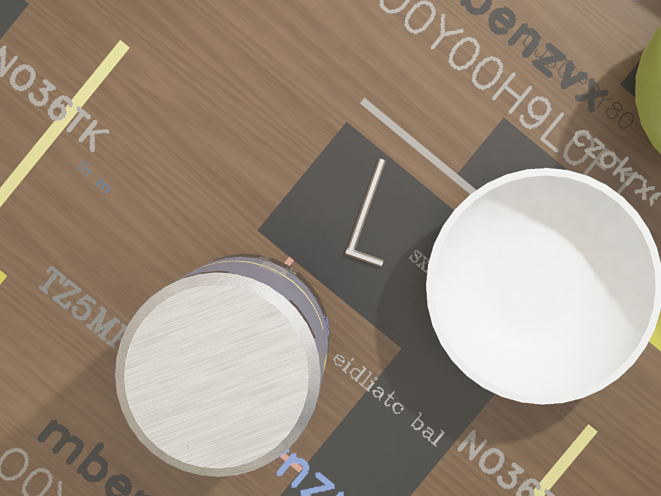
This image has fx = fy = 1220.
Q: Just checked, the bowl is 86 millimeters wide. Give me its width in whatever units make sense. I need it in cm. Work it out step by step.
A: True span = 8.6 cm (your figure)
No estimate is needed, so the answer is 8.6 cm.
